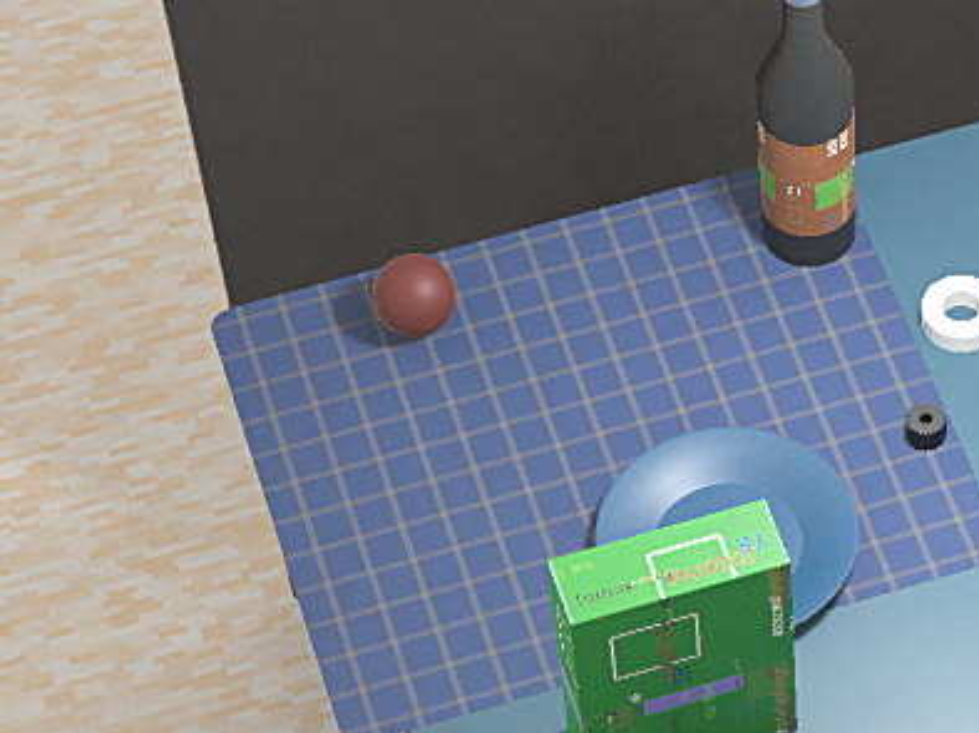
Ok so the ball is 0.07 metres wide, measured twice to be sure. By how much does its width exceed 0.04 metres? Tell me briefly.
That comes to 0.03 metres.
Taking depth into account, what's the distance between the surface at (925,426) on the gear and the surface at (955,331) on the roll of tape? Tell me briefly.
It comes to 0.11 metres.
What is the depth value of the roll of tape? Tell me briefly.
The camera is 3.53 metres from the roll of tape.
